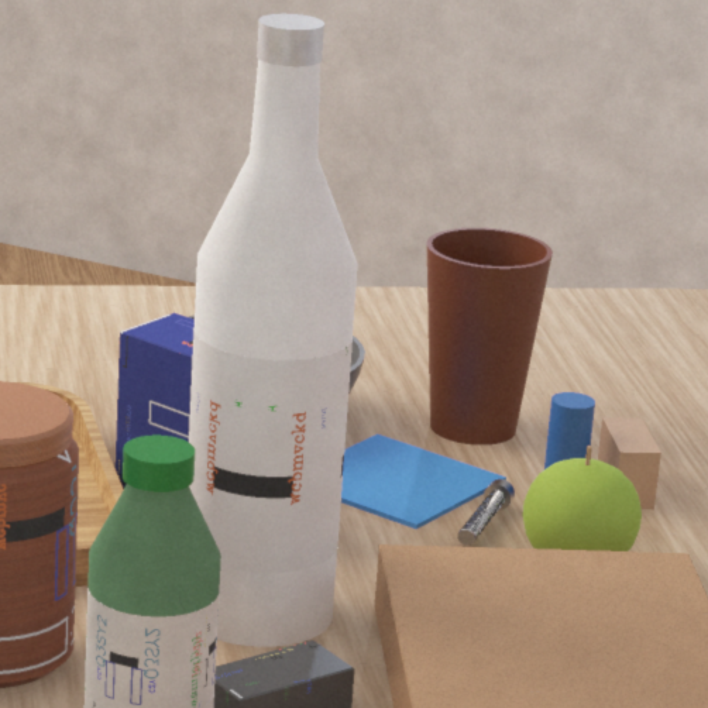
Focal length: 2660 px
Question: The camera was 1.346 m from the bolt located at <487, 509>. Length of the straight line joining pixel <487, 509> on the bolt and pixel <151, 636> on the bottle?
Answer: Approx. 0.343 m

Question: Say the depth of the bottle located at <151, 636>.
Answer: Approx. 1.037 m

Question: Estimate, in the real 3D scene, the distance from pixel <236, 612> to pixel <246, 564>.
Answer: Approx. 0.025 m

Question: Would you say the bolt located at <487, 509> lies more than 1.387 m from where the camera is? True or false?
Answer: False

